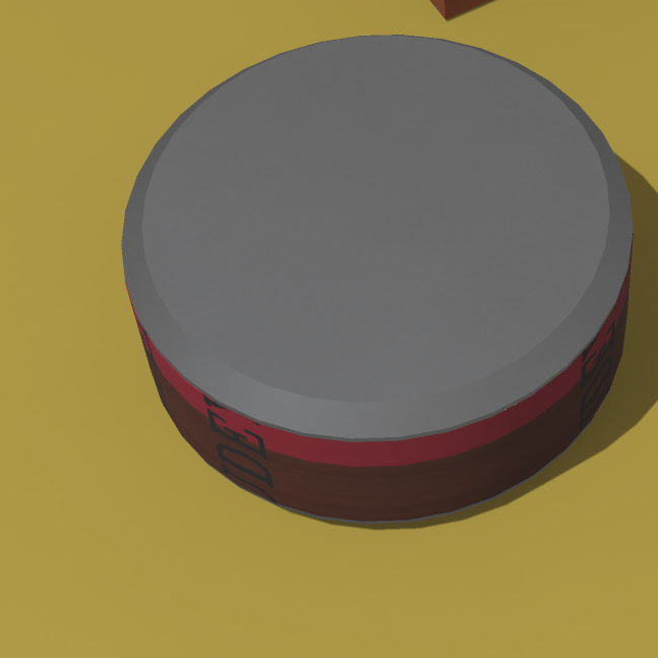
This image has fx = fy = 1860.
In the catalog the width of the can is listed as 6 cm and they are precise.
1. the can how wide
6 cm
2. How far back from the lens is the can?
22 cm
